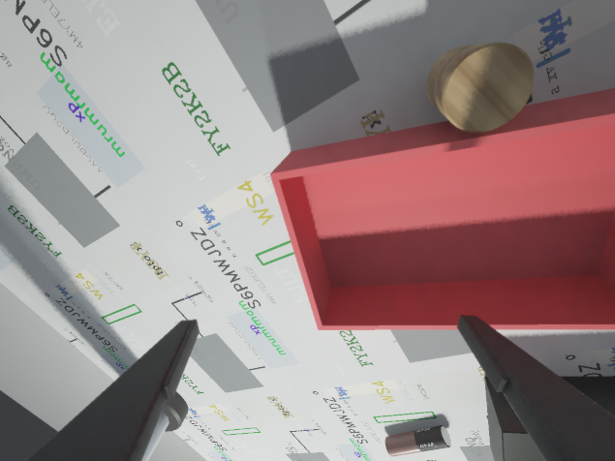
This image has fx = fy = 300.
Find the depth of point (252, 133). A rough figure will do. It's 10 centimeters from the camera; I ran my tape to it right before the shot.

10 centimeters

